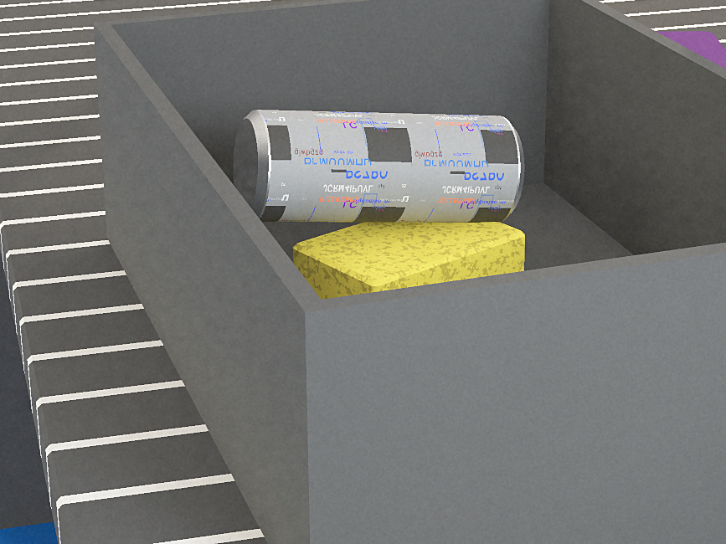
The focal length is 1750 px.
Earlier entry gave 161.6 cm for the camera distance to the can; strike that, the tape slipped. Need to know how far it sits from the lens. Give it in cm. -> The camera sees the can at a depth of 82.3 cm.
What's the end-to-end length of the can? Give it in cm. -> The true length of the can, not its pixel size, is 14 cm.
